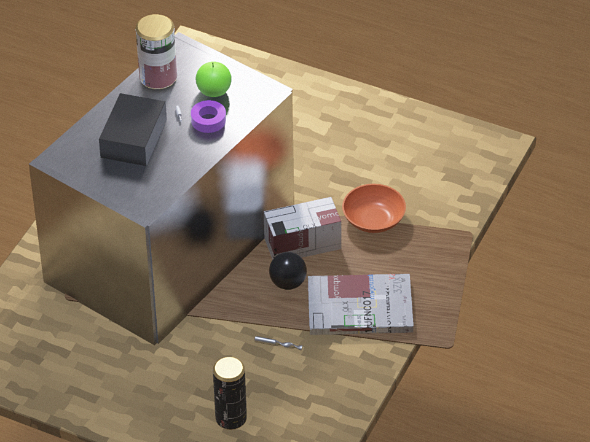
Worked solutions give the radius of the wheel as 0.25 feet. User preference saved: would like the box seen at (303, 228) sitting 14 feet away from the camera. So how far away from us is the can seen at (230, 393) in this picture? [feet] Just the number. 13.5
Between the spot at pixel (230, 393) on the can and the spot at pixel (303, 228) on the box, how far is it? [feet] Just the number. 1.4
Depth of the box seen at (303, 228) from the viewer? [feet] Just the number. 14.4
